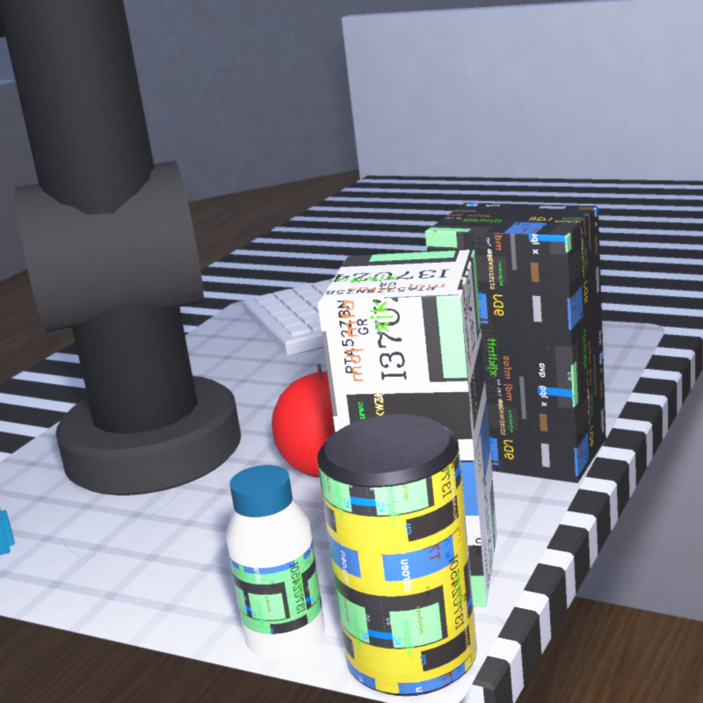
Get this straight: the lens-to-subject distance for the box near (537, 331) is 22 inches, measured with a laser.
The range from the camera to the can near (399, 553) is 16.4 inches.
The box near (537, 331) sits 22 inches from the camera.
